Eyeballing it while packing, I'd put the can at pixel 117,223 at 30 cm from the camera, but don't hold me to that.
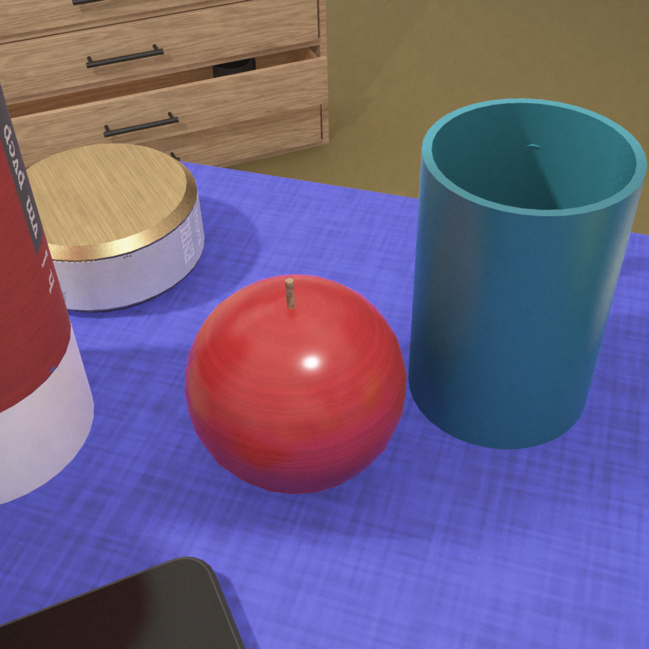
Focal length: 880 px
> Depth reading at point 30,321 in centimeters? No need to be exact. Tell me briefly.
The scene depth at point 30,321 is 27 cm.
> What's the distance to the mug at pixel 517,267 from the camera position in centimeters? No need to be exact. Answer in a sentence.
The distance from the camera to the mug at pixel 517,267 is 25 cm.
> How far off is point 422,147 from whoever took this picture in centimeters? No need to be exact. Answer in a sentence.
Relative to the camera, point 422,147 sits at a depth of 27 cm.
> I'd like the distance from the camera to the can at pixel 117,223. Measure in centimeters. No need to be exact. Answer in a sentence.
The range from the camera to the can at pixel 117,223 is 35 cm.
